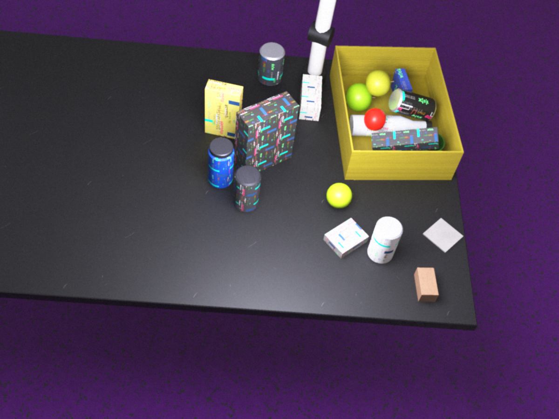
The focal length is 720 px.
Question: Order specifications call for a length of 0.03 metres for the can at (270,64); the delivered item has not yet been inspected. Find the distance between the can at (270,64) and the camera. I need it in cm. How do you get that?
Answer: Physical span ≈ 12.6 cm
Endpoints: (269, 85), (273, 42)
Span in the image = √((273 - 269)² + (85 - 42)²) = 43 px
Depth = focal length · physical span / span in the image = 720 · 12.6 / 43 = 211.0 cm
